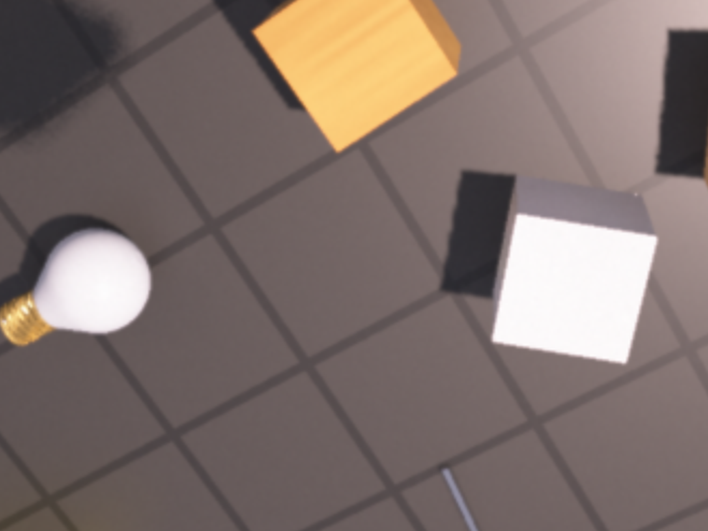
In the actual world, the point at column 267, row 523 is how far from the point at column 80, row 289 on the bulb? 9.4 cm.
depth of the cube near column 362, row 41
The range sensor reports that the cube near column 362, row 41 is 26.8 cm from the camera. 26.8 cm.
